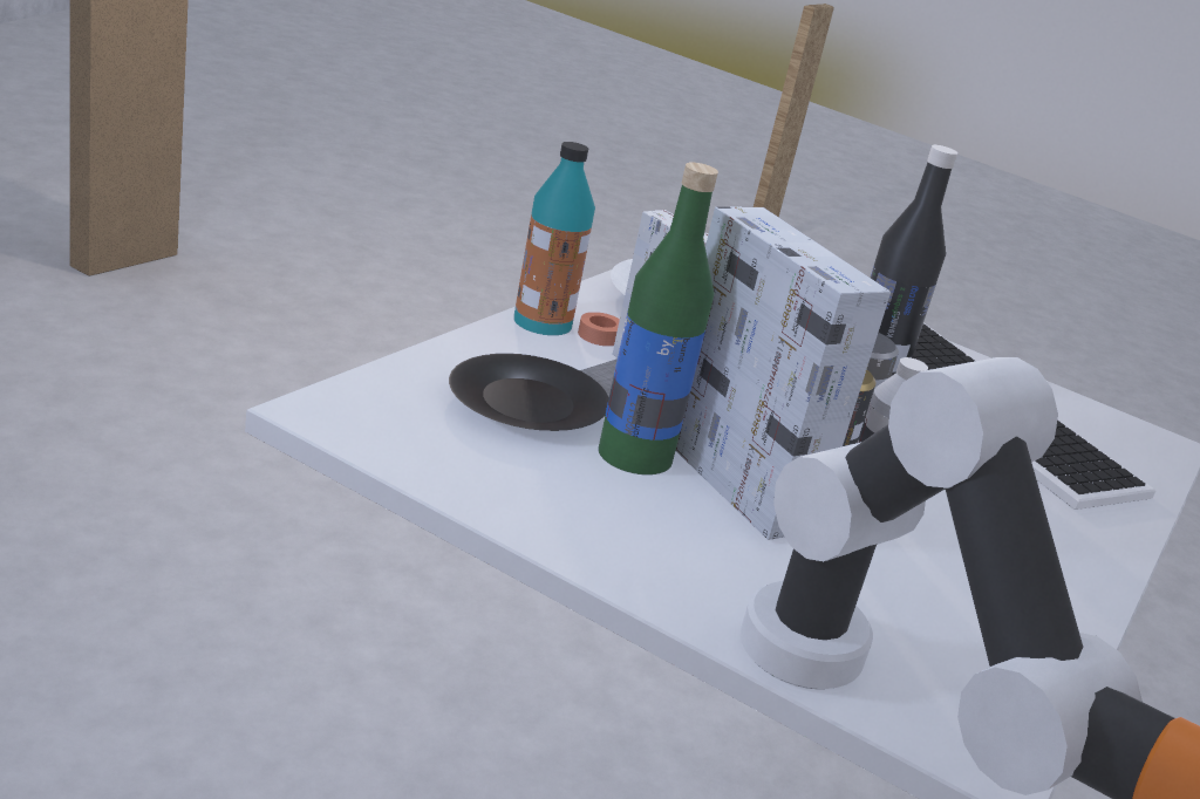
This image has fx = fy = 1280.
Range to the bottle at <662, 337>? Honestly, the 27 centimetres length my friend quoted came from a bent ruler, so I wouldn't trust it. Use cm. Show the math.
True size ≈ 30.5 cm
Endpoints: (634, 472), (700, 164)
Apparent size = sqrt((700 - 634)^2 + (472 - 164)^2) = 315 px
Distance from the camera = focal length * true size / apparent size = 1280 * 30.5 / 315 = 123.9 cm
